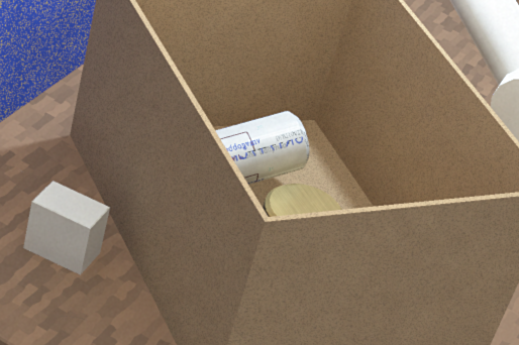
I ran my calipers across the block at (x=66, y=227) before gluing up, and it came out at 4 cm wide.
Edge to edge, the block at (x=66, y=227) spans 4 cm.
